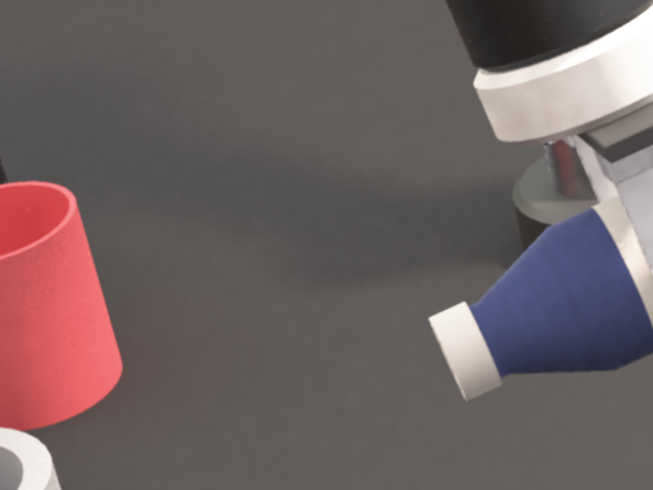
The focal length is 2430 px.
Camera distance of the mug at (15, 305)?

Approximately 115.7 centimetres.

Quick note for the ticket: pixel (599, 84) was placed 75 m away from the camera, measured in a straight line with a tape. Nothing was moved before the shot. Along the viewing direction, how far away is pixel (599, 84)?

75 m can't be right. It looks like about 75.4 centimetres.

